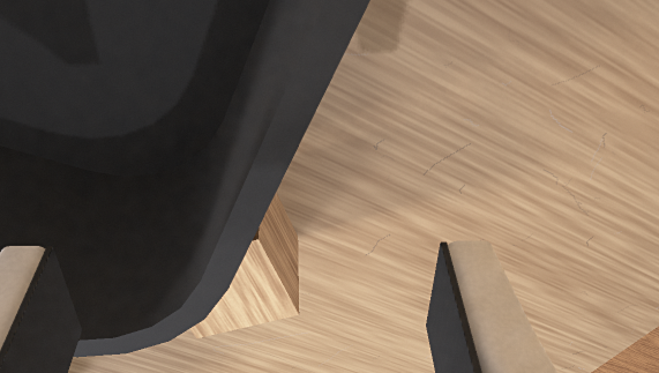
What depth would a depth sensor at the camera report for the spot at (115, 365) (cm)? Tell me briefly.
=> The camera depth at the spot at (115, 365) is 26.4 centimeters.
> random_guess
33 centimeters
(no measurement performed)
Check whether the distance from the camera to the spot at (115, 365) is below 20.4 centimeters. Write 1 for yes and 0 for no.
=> 0
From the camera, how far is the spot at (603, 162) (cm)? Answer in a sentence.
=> The distance between the lens and the spot at (603, 162) is 20.6 centimeters.
